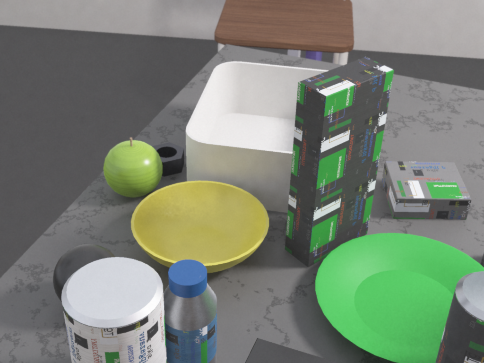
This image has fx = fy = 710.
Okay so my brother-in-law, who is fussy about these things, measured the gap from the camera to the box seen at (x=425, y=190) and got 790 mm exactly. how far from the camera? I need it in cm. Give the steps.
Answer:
Distance: about 79.0 cm (your figure)
There's nothing to calculate: the depth is 79.0 cm.
